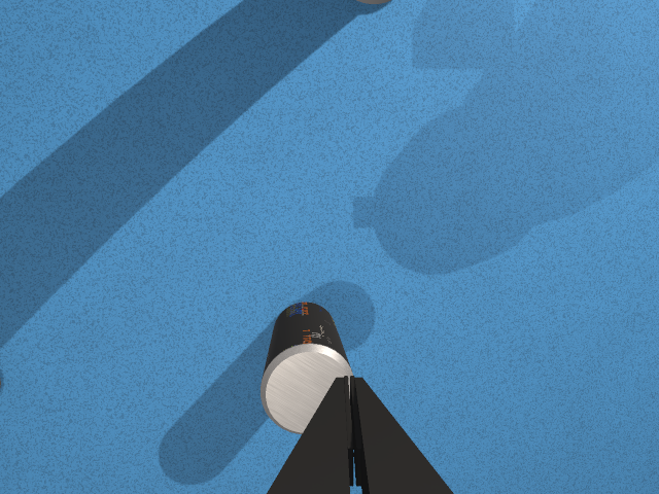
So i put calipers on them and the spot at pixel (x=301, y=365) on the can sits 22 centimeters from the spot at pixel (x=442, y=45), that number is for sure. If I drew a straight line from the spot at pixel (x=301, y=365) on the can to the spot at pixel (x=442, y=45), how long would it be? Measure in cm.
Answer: 22
